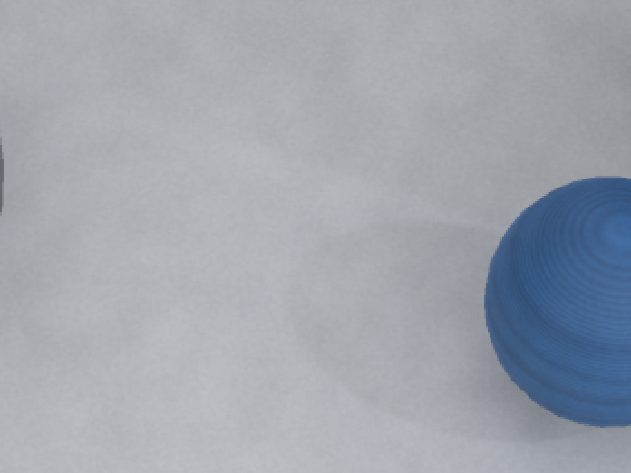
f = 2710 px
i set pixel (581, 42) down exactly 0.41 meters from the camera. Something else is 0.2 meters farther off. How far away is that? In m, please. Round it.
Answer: 0.61 meters
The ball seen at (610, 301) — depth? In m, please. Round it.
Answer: 0.35 meters
